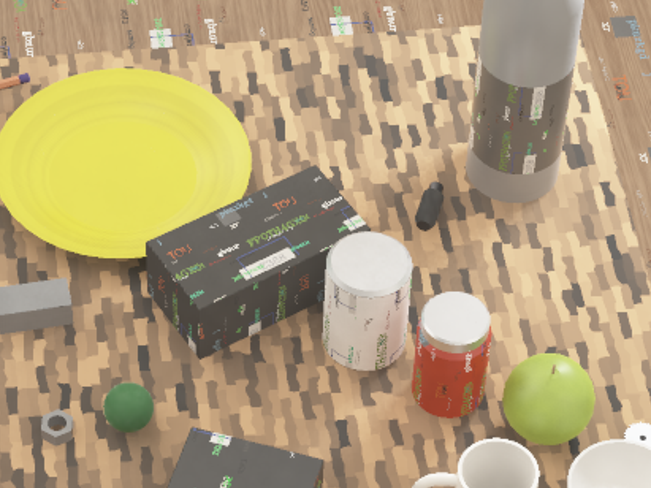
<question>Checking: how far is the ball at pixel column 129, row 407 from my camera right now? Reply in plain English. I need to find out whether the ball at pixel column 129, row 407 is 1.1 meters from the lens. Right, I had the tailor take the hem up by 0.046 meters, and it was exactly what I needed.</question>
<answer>The range from the camera to the ball at pixel column 129, row 407 is 2.21 meters.</answer>
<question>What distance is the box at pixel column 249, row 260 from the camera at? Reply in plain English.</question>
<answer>In camera coordinates, the box at pixel column 249, row 260 has a depth of 2.28 meters.</answer>
